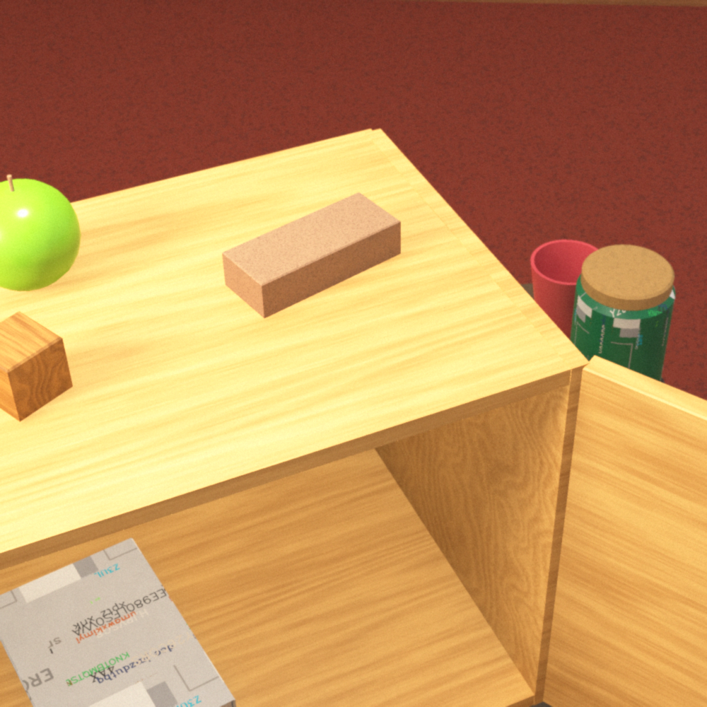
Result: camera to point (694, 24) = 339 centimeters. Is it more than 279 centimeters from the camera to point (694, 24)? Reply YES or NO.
YES
